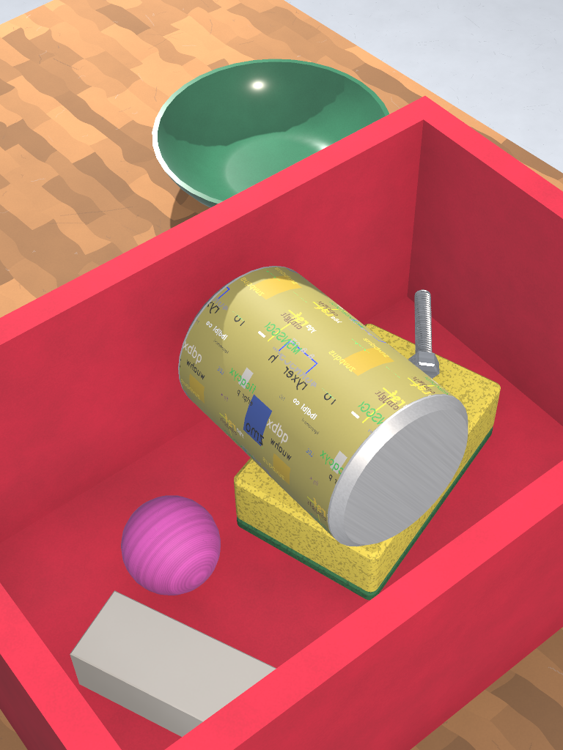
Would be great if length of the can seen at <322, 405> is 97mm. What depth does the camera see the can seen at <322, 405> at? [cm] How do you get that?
True size ≈ 12.6 cm
Endpoints: (198, 312), (435, 500)
Apparent size = √((435 − 198)² + (500 − 312)²) = 303 px
Focal length ≈ 1200 px
Distance = focal length × true size / apparent size = 1200 × 12.6 / 303 = 49.9 cm
